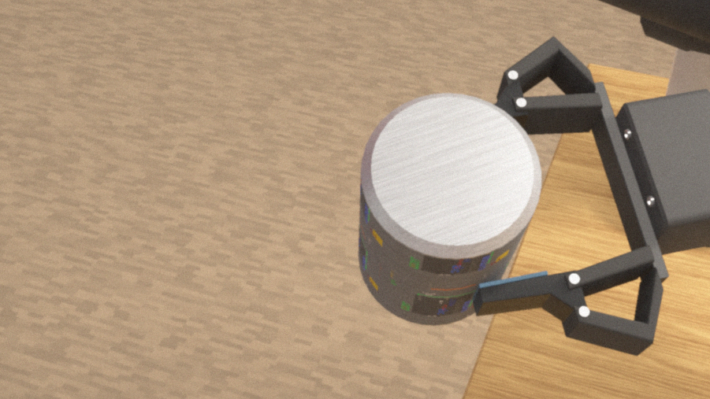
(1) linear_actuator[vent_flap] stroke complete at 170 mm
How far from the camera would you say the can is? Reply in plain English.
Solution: Depth: 369 mm.
